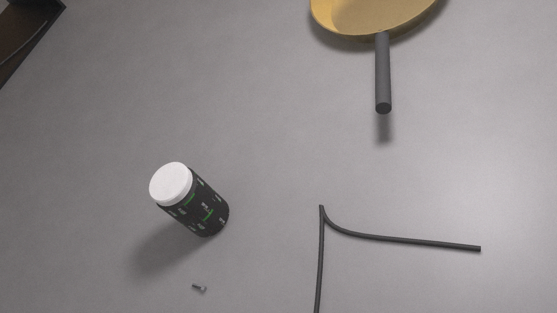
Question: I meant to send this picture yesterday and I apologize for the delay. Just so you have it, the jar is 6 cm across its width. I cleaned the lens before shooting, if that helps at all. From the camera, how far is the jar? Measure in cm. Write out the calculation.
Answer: Actual size: about 6.0 cm (as stated)
Endpoints: (173, 217), (205, 182)
Size in the image = sqrt((205 - 173)^2 + (217 - 182)^2) = 47 px
Focal length: about 490 px
Distance from the camera = focal length * actual size / size in the image = 490 * 6.0 / 47 = 62.6 cm
